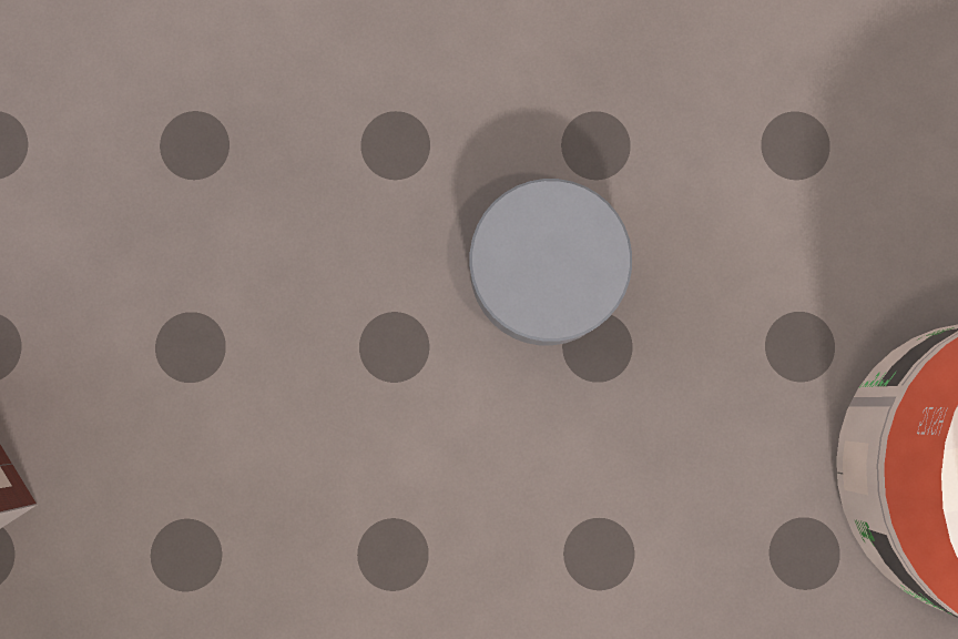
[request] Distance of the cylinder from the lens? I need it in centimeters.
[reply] approximately 48.8 cm
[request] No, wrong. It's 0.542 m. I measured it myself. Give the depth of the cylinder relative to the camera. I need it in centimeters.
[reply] 54.2 cm
